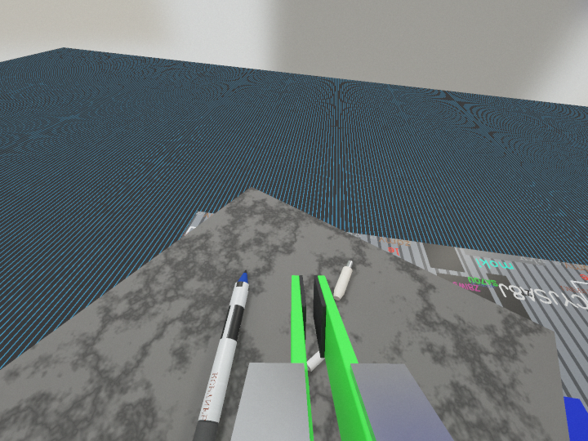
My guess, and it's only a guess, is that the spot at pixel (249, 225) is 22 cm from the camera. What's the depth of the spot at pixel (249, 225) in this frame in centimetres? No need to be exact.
~29 cm.
